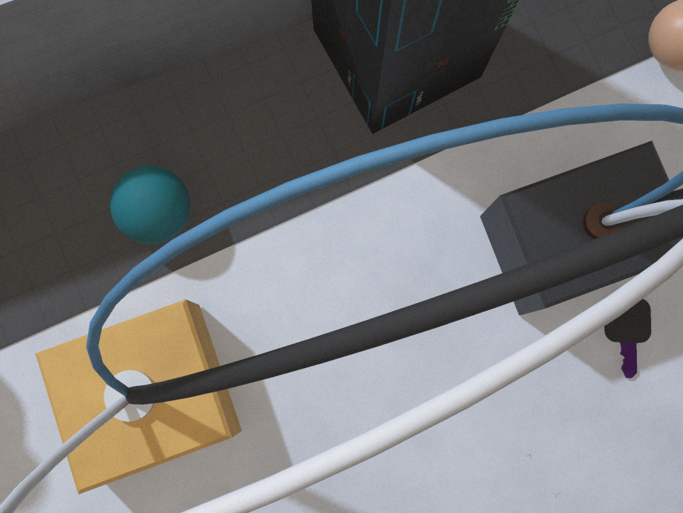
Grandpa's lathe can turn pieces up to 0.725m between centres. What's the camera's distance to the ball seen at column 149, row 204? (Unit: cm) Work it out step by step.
True span ≈ 4.2 cm
Opposite edges: (110, 205), (190, 205)
Apparent span = 190 − 110 = 80 px
Focal length ≈ 760 px
Distance = focal length × true span ÷ apparent span = 760 × 4.2 ÷ 80 = 39.9 cm
